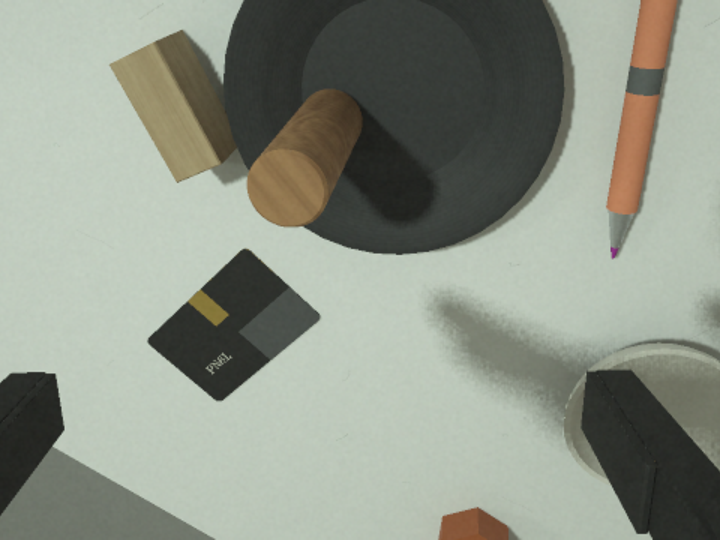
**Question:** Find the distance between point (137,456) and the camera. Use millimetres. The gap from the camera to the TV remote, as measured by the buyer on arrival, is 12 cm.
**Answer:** around 435mm

